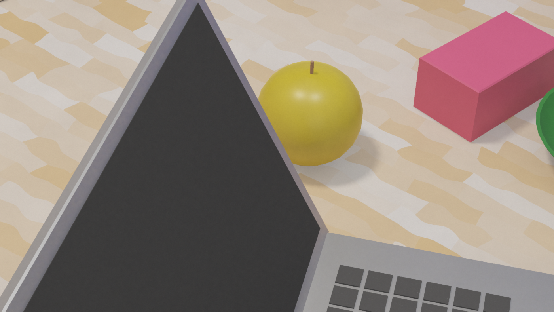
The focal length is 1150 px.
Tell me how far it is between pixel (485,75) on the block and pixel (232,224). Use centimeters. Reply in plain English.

Around 28.6 cm, point to point.

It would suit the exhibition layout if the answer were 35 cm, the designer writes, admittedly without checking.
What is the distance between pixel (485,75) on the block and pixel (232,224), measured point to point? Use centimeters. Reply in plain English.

Around 28.6 cm.

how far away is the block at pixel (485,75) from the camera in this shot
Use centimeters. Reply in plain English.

Roughly 85.6 cm from the viewpoint.

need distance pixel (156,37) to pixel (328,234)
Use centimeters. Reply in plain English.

approx 20.7 cm

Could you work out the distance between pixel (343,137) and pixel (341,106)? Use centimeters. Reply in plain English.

About 2.3 cm apart.

